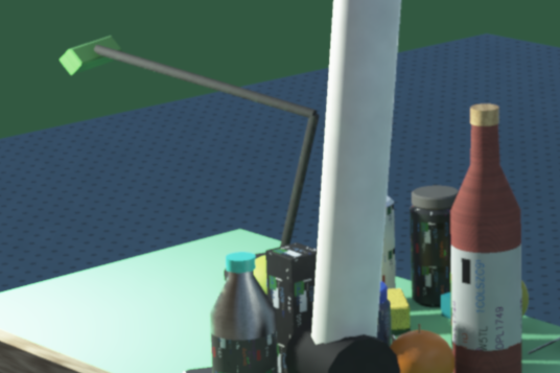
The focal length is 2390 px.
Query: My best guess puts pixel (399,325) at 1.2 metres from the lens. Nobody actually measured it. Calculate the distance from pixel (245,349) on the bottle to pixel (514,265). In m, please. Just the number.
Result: 0.3
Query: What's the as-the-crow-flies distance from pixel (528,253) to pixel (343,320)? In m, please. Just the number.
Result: 4
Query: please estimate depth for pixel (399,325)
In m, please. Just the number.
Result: 2.8
